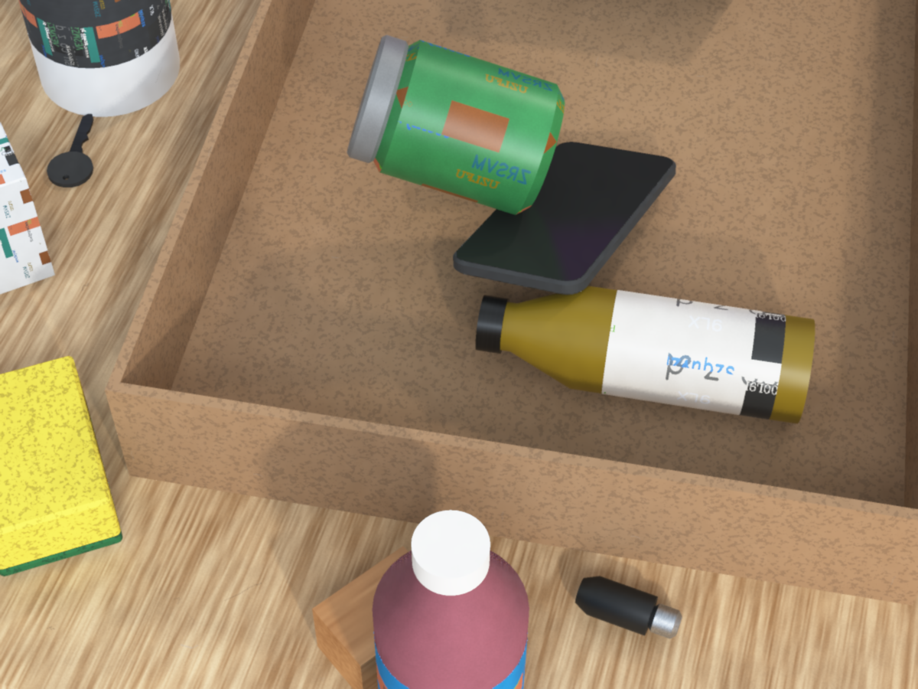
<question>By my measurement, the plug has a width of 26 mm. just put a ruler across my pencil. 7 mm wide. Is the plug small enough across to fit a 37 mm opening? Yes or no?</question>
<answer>Yes</answer>
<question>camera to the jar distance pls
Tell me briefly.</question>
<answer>1110 mm from the camera.</answer>
